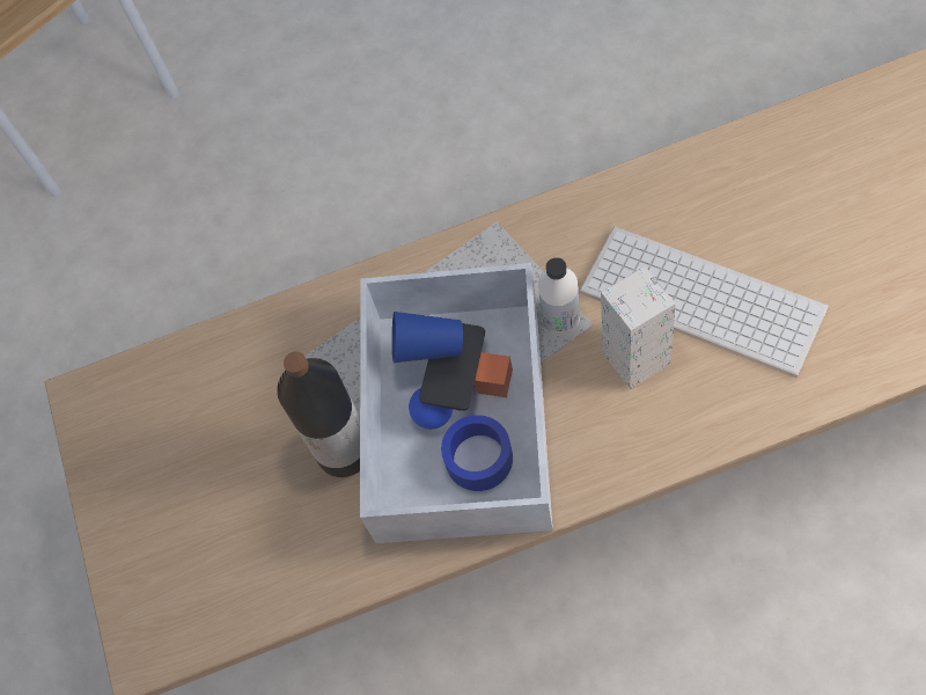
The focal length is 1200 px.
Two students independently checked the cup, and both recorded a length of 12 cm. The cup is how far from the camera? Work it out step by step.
Real size ≈ 12.0 cm, as given
Endpoints: (391, 337), (462, 337)
Size in the image = 462 − 391 = 71 px
Depth = focal length × real size ÷ size in the image = 1200 × 12.0 ÷ 71 = 202.8 cm
